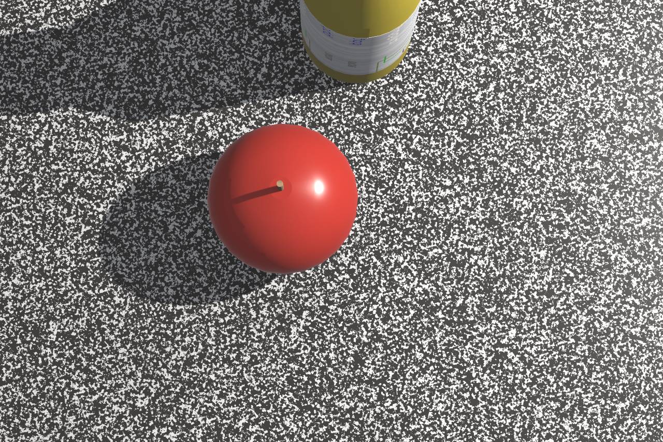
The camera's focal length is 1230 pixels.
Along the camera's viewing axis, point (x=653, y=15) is 0.544 m out.
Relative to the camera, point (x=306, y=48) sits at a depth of 0.535 m.
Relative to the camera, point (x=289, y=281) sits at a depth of 0.527 m.
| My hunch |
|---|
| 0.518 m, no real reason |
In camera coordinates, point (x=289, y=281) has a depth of 0.527 m.
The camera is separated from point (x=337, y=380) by 0.521 m.
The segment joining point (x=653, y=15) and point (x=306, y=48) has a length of 0.155 m.
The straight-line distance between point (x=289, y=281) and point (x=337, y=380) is 0.047 m.
